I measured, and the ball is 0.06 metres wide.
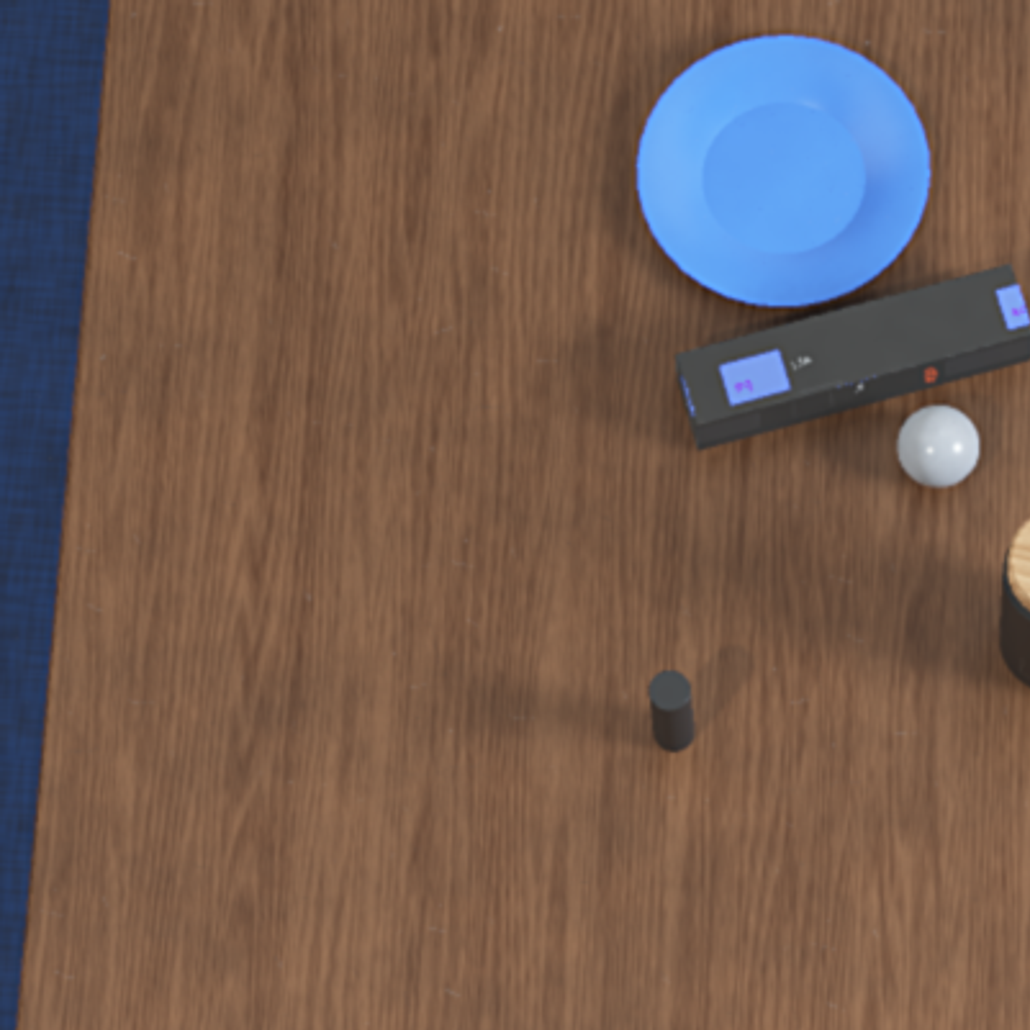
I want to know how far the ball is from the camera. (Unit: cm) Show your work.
Actual span = 6.0 cm (from the question)
Endpoints: (909, 418), (966, 474)
Span in the image = √((966 - 909)² + (474 - 418)²) = 80 px
Focal length ≈ 6000 px
Distance = focal length × actual span / span in the image = 6000 × 6.0 / 80 = 450.0 cm
